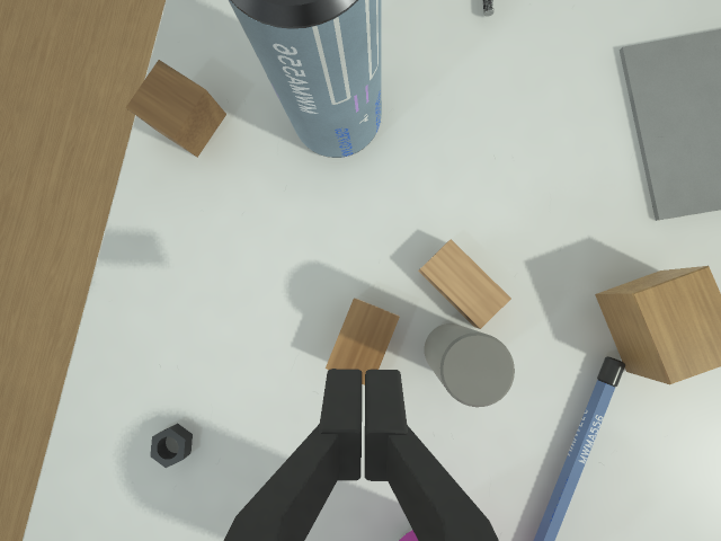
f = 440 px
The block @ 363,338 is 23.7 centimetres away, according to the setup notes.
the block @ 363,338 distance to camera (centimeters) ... 23.7
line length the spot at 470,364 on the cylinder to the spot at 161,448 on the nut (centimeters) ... 18.6
